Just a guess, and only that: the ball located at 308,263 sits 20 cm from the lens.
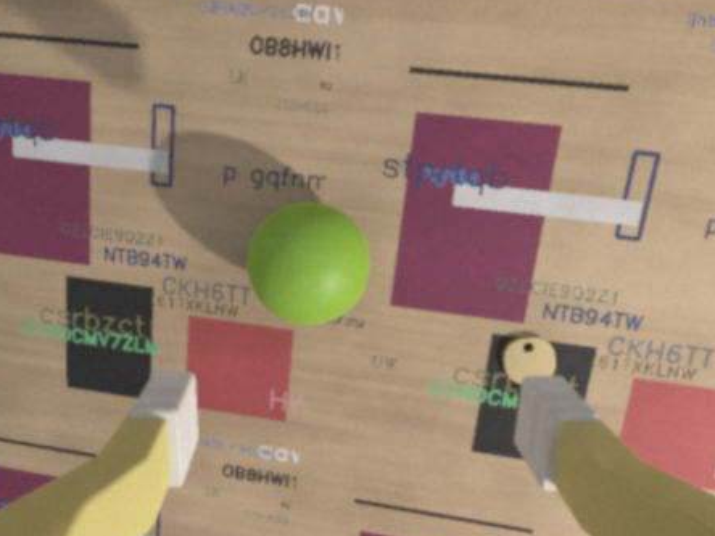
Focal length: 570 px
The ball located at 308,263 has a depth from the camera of 18 cm.
